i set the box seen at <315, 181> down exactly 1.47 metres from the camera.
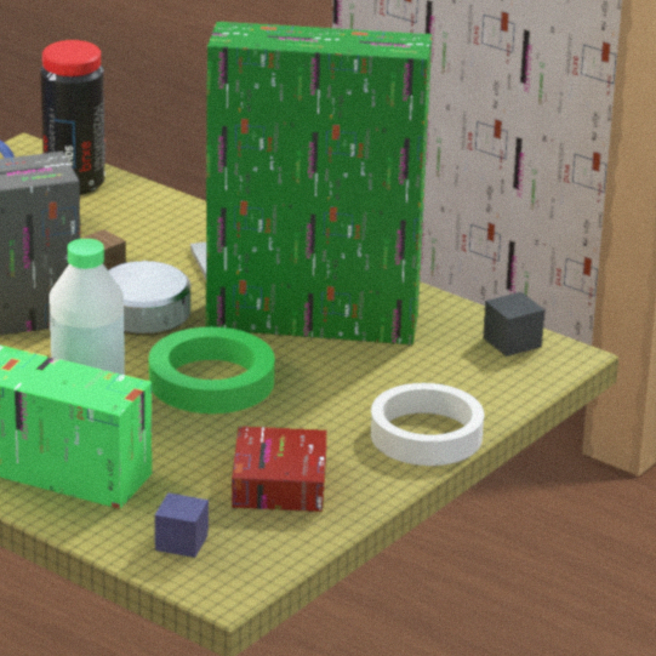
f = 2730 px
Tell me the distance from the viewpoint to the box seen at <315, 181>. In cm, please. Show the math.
Depth = 147.0 cm (your figure)
So the depth is 147.0 cm.
